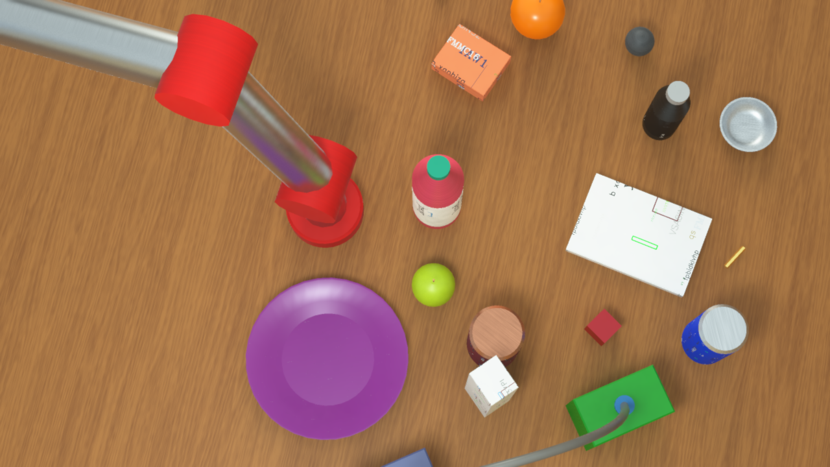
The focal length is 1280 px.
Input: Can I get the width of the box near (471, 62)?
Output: About 0.09 m across.
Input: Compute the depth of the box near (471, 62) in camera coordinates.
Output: The box near (471, 62) sits about 1.86 m away.
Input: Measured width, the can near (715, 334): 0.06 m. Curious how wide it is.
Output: 0.06 m
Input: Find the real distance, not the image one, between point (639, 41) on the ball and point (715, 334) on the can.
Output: 0.42 m
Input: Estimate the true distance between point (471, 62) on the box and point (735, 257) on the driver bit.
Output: I get 0.44 m.
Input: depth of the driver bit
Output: It's 1.7 m away.
